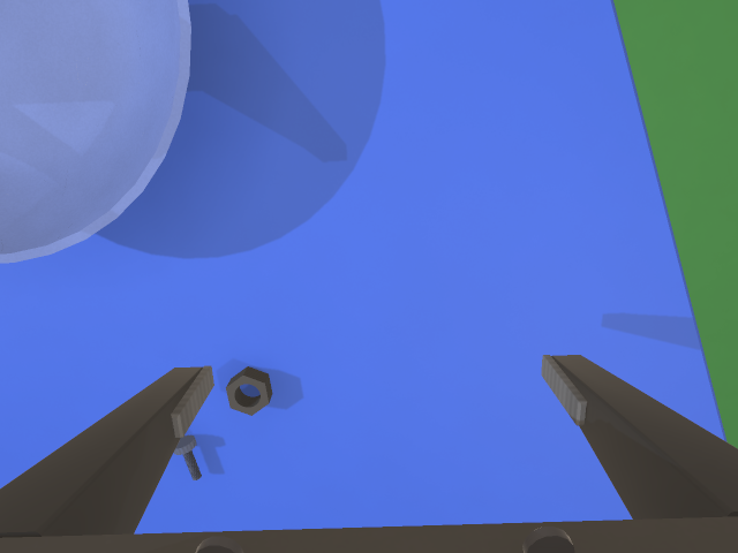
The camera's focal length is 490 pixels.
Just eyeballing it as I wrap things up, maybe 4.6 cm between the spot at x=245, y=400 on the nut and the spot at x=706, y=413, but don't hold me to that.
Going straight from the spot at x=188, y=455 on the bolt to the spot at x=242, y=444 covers 2.2 cm.
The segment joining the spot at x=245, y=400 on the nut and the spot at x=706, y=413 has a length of 19.8 cm.
